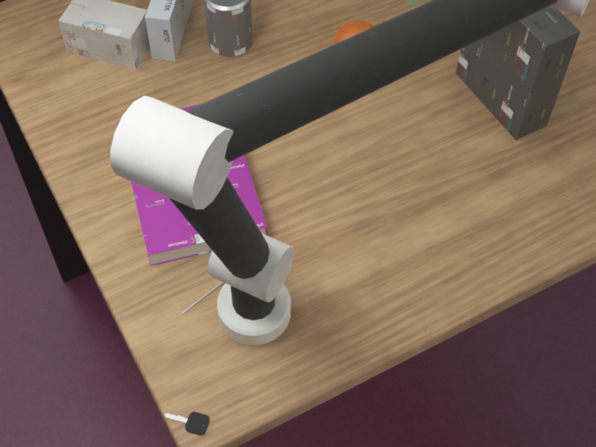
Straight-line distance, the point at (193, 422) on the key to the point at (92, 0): 720 mm.
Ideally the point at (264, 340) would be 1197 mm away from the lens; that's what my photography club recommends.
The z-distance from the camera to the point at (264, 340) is 1226 mm.
